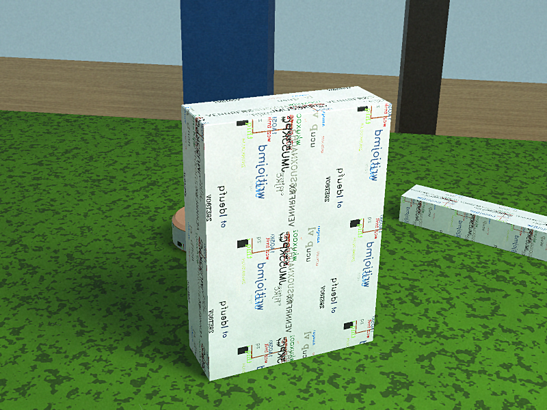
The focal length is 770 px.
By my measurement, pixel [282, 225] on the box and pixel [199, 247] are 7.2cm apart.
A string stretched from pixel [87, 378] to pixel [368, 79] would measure 473.1cm.
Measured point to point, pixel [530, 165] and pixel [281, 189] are 67cm apart.
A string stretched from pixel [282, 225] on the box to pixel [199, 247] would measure 7.2cm.
